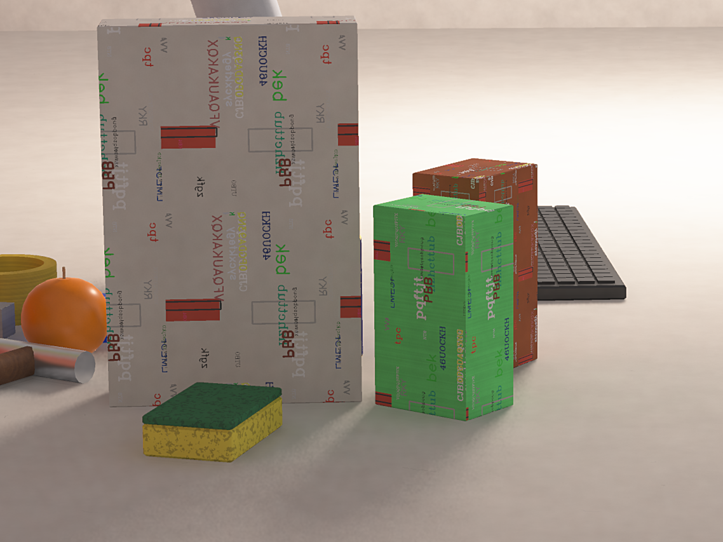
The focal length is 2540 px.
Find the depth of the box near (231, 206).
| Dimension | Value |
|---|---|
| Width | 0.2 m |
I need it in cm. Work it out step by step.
Real size ~ 20.0 cm (given)
Edges: (103, 213), (359, 209)
Apparent size = sqrt((359 - 103)**2 + (213 - 209)**2) = 256 px
Distance from the camera = focal length * real size / apparent size = 2540 * 20.0 / 256 = 198.4 cm
